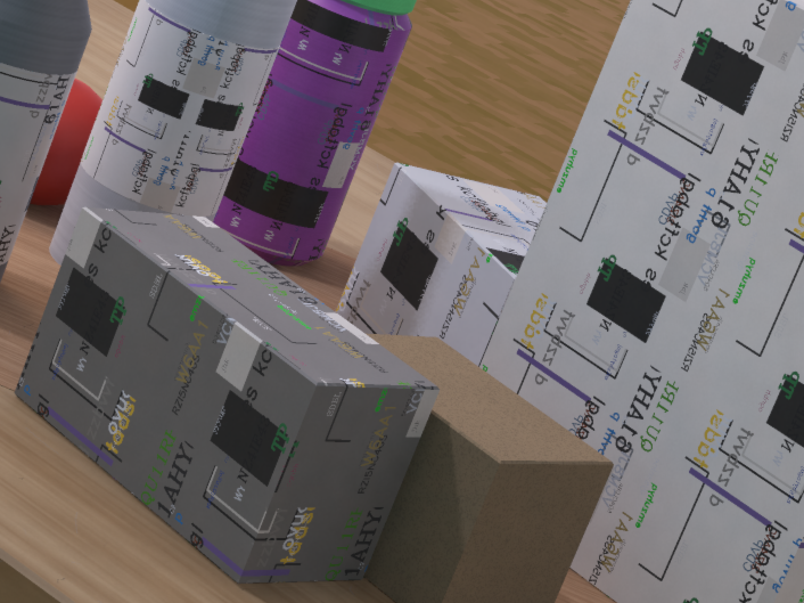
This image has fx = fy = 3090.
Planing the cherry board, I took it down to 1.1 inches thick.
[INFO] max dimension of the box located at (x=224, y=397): 6 inches
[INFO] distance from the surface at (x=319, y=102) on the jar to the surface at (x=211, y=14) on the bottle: 5 inches
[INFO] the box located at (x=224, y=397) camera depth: 41 inches
